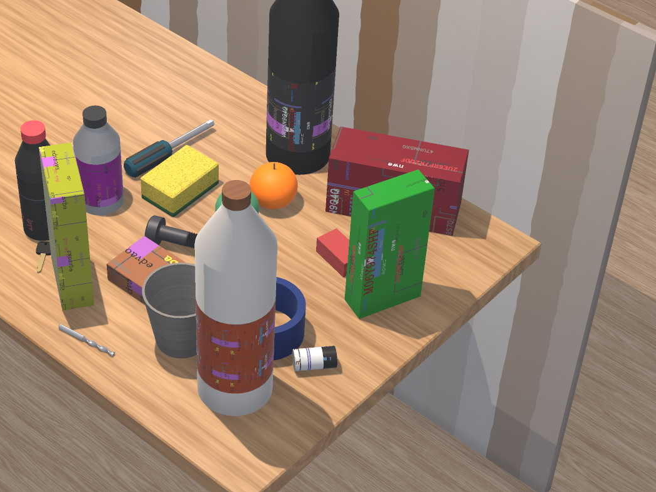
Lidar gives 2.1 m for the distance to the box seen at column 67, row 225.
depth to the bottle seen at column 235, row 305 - 1.9 m
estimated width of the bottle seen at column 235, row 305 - 0.1 m
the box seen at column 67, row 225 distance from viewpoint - 2.1 m
